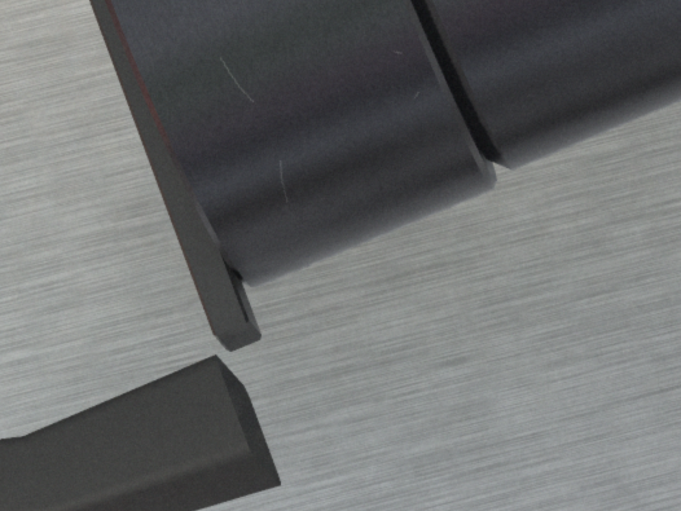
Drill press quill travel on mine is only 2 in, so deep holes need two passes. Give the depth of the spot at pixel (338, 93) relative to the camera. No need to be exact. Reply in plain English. 27 in or so.
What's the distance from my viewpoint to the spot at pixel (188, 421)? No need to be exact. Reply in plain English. Estimated at 27 in.
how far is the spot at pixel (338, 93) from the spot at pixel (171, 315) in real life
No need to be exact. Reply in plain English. Around 6 in.
